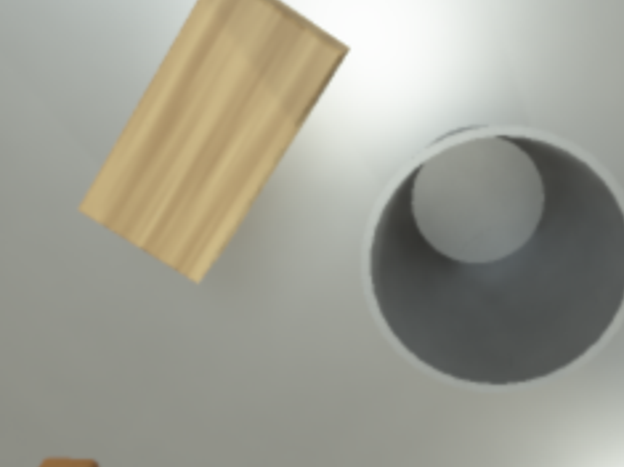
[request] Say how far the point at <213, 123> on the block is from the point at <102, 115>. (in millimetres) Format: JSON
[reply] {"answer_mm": 72}
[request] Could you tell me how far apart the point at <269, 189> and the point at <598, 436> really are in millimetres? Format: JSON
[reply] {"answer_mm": 184}
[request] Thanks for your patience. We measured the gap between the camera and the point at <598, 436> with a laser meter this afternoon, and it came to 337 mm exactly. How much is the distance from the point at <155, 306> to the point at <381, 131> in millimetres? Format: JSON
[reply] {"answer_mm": 116}
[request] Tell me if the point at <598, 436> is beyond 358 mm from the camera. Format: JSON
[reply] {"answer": false}
